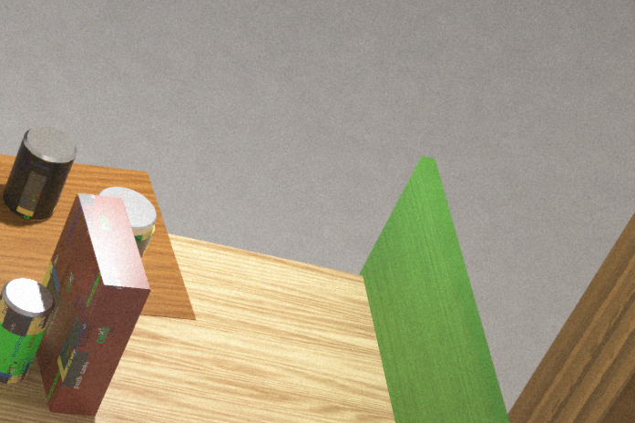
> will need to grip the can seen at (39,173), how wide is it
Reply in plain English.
My estimate is 0.07 m.
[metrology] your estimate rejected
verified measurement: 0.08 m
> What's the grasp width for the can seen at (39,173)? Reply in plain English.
No need to estimate: it's 0.08 m.
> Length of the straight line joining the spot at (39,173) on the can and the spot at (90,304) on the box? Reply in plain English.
It comes to 0.4 m.
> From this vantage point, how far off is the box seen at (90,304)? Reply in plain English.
It's 2.61 m away.
